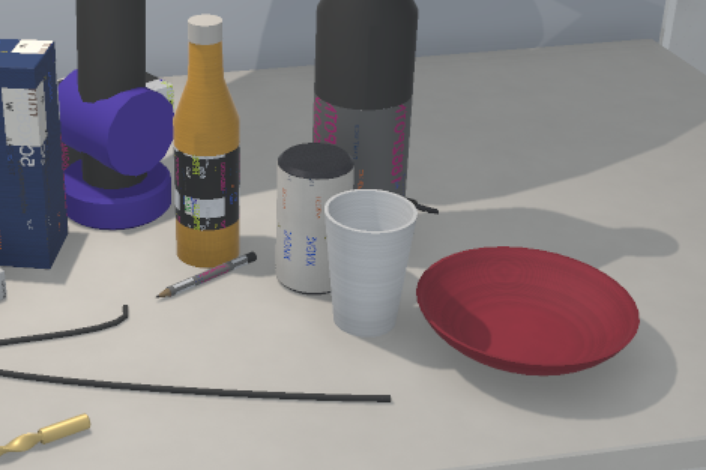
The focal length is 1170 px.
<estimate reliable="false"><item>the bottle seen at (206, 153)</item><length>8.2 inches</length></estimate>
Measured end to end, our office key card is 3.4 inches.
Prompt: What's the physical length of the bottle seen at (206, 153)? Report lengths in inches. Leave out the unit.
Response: 9.3

